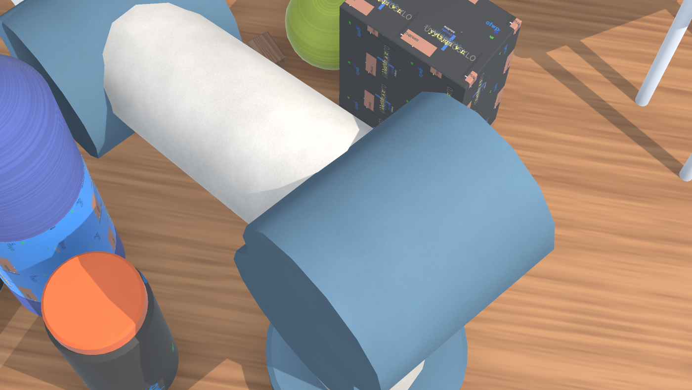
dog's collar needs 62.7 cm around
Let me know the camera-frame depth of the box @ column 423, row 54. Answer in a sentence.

Seen from the camera, the box @ column 423, row 54 lies at a depth of 74.7 cm.

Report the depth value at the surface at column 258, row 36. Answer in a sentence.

Along the camera's viewing axis, the surface at column 258, row 36 is 91.9 cm out.

